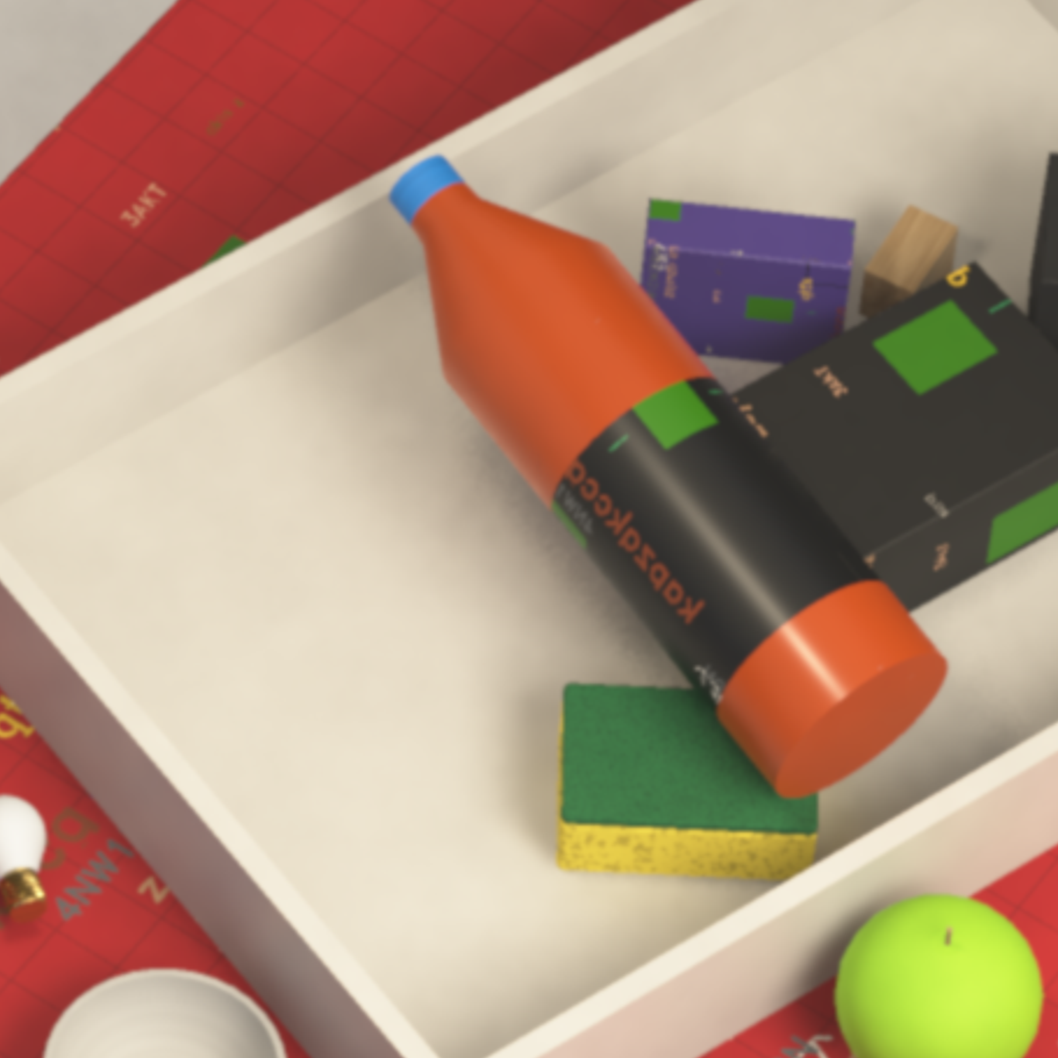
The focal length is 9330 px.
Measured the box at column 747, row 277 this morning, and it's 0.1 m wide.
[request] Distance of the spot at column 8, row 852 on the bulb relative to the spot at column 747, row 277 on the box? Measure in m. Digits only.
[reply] 0.5
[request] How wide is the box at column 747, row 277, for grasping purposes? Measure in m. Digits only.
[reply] 0.1
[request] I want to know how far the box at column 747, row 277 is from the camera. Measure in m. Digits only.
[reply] 4.6
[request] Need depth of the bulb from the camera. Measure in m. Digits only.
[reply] 4.4
